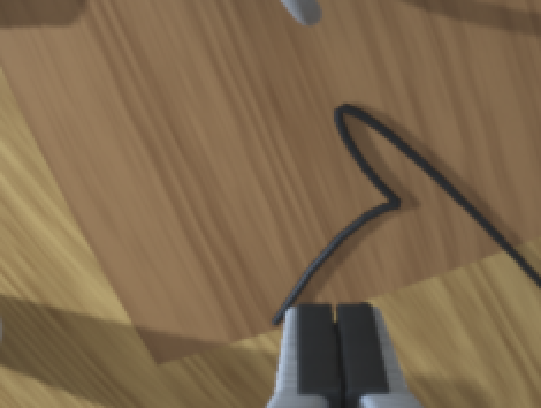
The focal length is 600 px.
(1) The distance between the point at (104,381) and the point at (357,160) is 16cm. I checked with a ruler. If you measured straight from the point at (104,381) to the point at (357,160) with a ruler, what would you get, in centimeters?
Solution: Straight line: 16 cm.
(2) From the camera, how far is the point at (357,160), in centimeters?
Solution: That's 22.4 cm.
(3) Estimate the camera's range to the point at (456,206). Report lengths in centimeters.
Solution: The depth is 23.3 cm.
